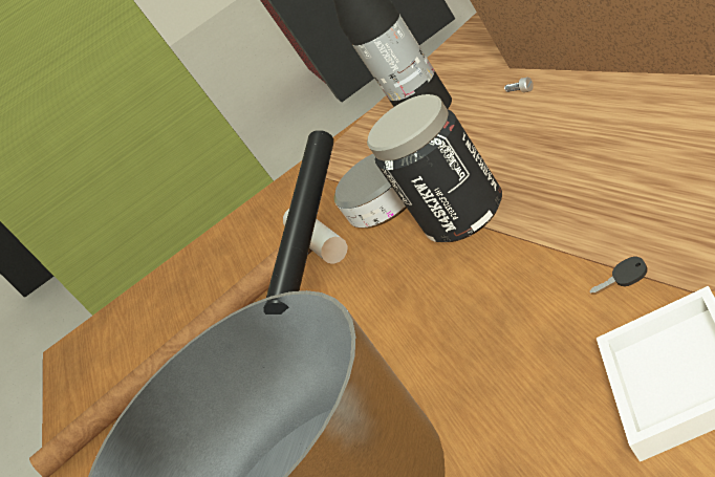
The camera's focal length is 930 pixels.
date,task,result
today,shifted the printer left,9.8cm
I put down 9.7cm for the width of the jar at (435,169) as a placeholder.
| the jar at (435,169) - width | 7.7cm |
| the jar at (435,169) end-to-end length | 12.6cm |
